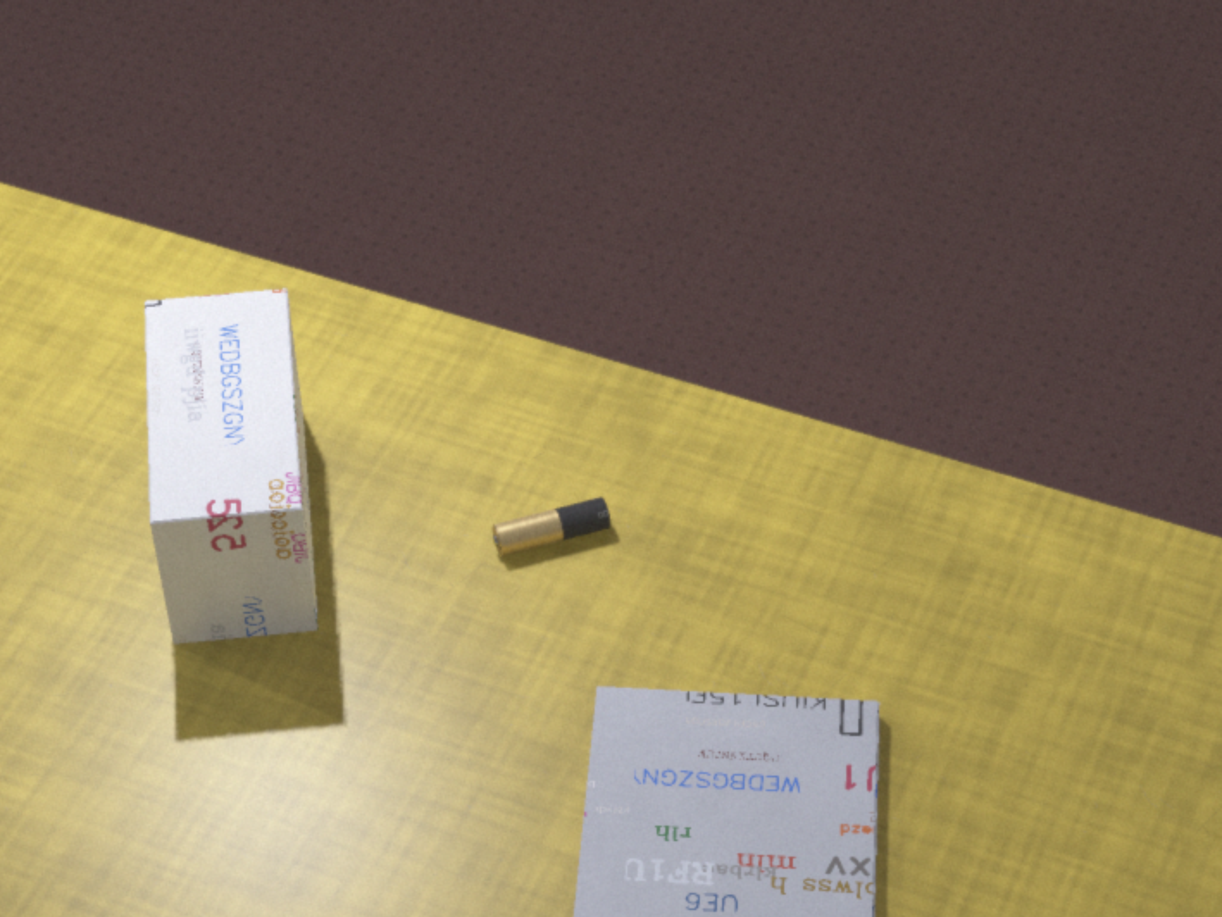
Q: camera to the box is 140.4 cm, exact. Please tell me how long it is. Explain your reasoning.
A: Depth = 140.4 cm (as stated)
Endpoints: (214, 296), (238, 636)
Apparent size = sqrt((238 - 214)**2 + (636 - 296)**2) = 341 px
Focal length ~ 2940 px
Physical size = depth * apparent size / focal length = 140.4 * 341 / 2940 = 16.3 cm
